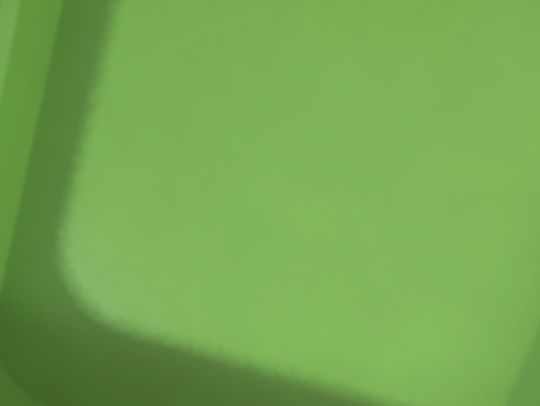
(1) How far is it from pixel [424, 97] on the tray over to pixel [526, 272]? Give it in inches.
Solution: The distance is about 2.7 in.
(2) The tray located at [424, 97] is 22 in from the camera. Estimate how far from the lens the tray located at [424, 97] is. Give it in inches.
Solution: You said it's 22 in.
